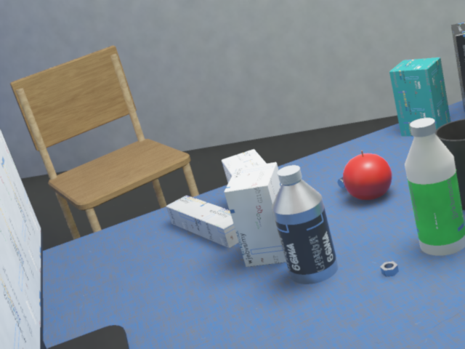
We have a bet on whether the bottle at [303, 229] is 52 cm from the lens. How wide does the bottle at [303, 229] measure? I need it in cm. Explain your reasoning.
Distance ≈ 92.8 cm
Opposite edges: (277, 230), (326, 218)
Size in the image = √((326 - 277)² + (230 - 218)²) = 50 px
Focal length ≈ 710 px
Actual size = distance × size in the image / focal length = 92.8 × 50 / 710 = 6.5 cm
